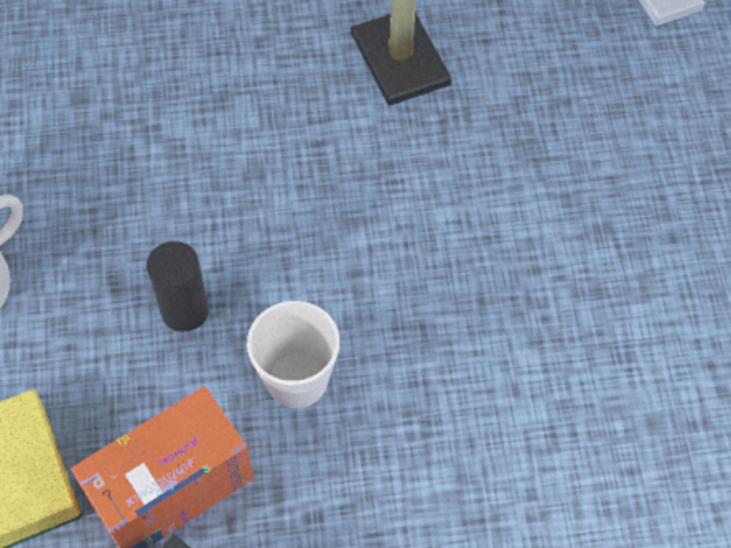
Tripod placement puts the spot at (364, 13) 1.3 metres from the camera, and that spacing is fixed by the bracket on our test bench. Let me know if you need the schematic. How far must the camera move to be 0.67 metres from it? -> 0.63 metres
